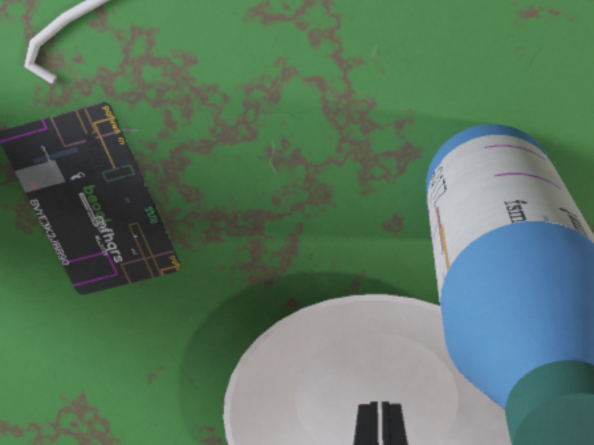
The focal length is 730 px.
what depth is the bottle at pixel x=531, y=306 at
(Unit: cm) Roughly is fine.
19 centimetres.
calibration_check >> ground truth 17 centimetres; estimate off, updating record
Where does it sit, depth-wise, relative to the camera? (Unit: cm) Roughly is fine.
17 centimetres.
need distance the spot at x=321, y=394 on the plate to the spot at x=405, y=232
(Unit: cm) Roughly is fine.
9 centimetres.
